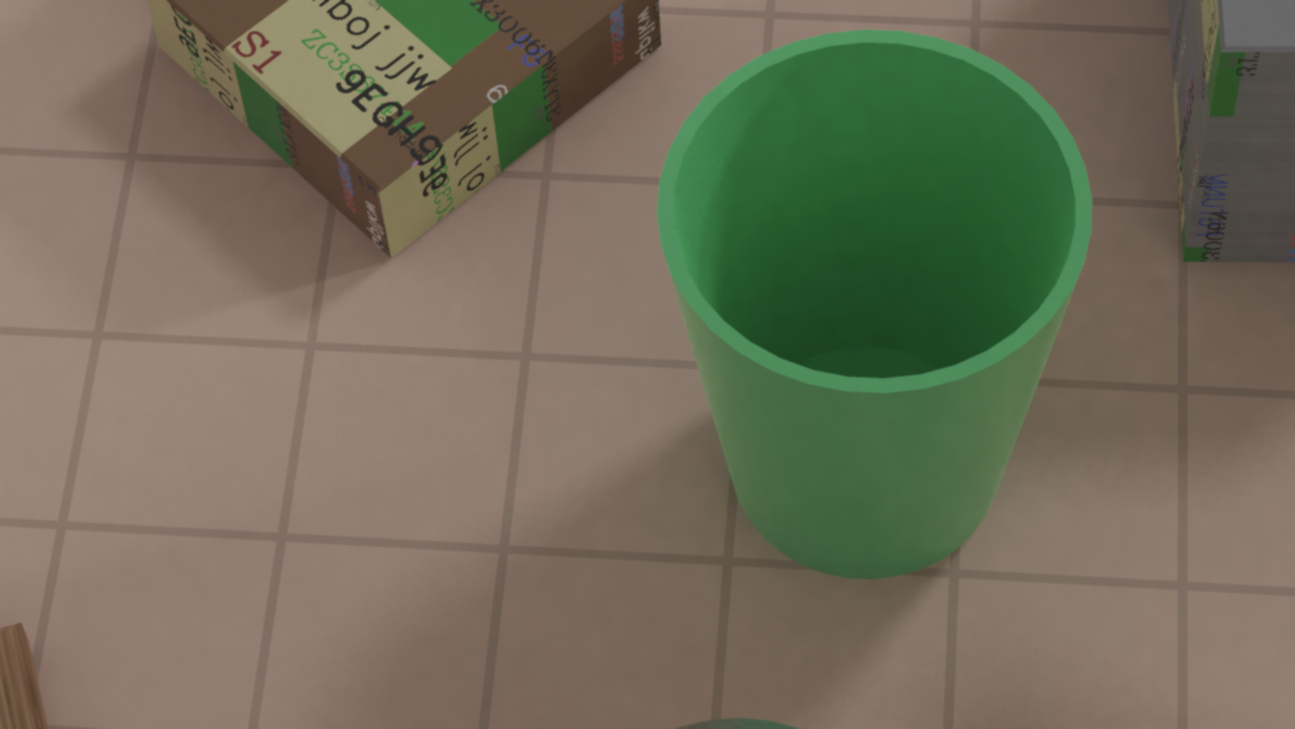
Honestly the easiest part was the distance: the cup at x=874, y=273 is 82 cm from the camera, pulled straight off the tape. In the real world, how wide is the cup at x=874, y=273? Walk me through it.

Distance from the camera ≈ 82.0 cm (given)
Edge pixels: (658, 219), (1044, 367)
Apparent size = √((1044 − 658)² + (367 − 219)²) = 413 px
Focal length ≈ 3440 px
True size = distance from the camera × apparent size / focal length = 82.0 × 413 / 3440 = 9.8 cm
